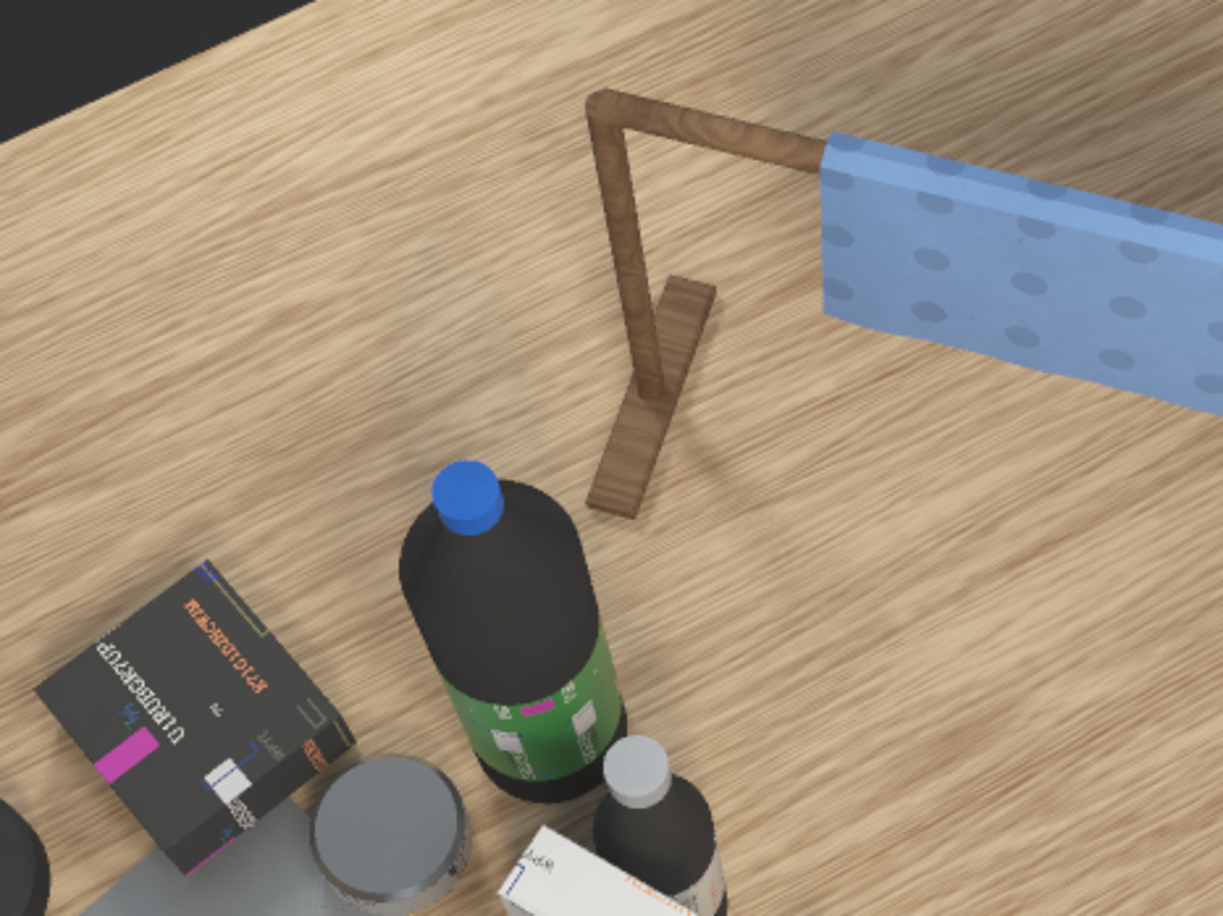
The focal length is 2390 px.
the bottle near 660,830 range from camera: 114.5 centimetres
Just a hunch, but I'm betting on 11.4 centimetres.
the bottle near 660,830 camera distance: 114.5 centimetres
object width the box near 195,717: 11.6 centimetres
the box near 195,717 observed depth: 130.7 centimetres
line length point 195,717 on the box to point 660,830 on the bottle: 31.5 centimetres
